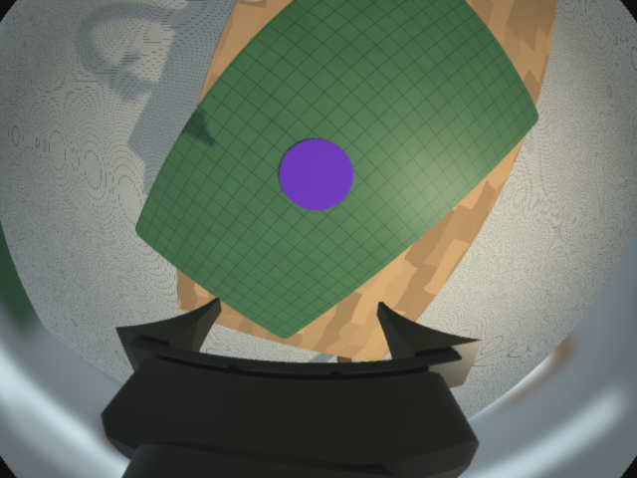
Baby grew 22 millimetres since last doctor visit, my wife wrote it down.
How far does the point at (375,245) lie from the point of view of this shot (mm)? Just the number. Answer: 386
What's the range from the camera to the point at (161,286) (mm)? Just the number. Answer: 1507
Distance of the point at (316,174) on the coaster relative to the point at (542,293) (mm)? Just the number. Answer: 2605
